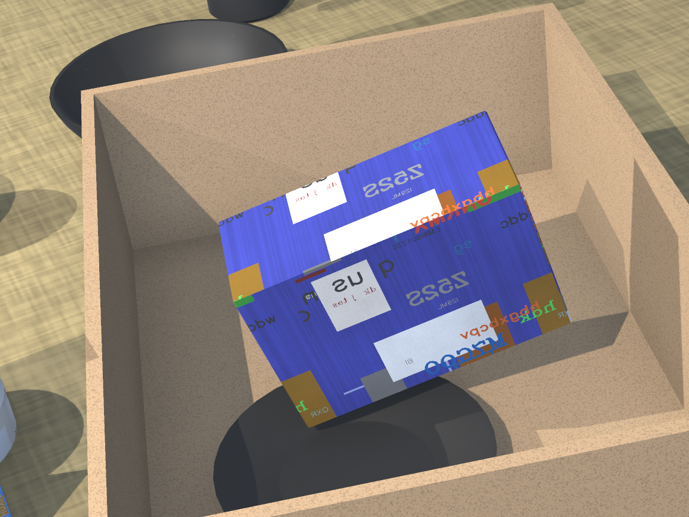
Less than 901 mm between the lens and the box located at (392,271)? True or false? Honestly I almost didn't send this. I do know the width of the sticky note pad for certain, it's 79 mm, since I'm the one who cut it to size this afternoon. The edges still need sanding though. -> True.
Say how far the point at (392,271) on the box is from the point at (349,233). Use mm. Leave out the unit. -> 28
